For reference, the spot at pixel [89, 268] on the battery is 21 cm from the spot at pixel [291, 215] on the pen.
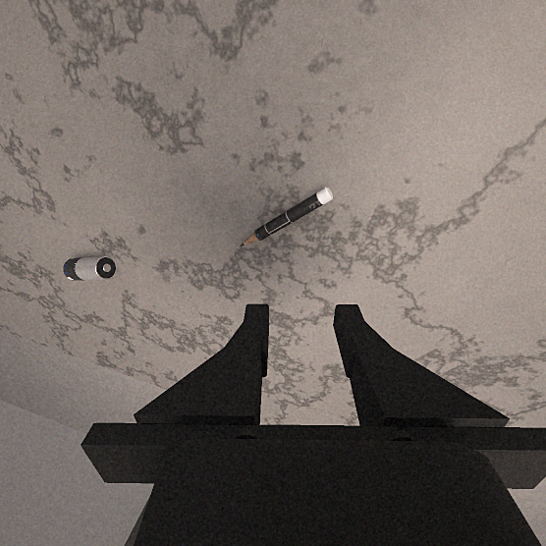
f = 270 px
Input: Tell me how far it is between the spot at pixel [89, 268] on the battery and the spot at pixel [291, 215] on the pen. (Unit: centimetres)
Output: 21 cm
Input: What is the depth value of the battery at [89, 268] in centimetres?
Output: 27 cm
